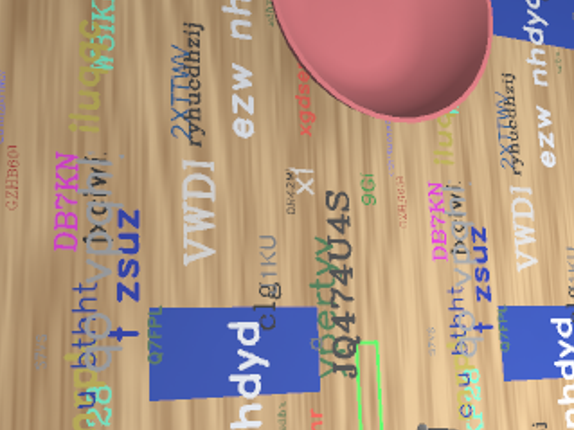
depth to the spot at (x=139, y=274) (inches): 13
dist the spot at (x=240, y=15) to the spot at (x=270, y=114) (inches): 2
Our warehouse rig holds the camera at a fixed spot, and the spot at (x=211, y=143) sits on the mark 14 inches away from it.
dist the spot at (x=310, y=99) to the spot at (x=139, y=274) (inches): 6
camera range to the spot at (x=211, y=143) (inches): 14
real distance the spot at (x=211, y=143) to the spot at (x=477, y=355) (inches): 8
